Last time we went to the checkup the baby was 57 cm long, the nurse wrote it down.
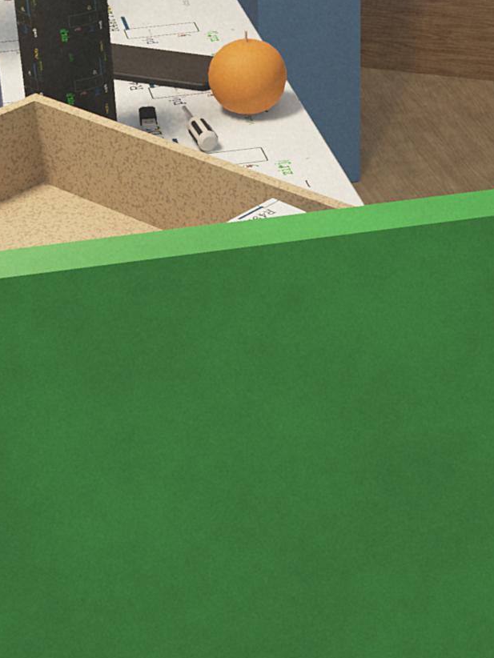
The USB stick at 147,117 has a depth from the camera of 143.2 cm.
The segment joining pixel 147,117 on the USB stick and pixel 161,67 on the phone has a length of 11.8 cm.
